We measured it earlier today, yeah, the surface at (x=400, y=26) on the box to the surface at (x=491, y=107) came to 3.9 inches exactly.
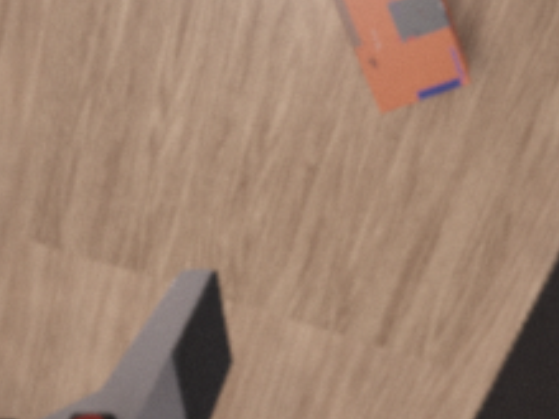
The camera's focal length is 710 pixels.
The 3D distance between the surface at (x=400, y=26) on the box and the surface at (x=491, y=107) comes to 3.9 inches.
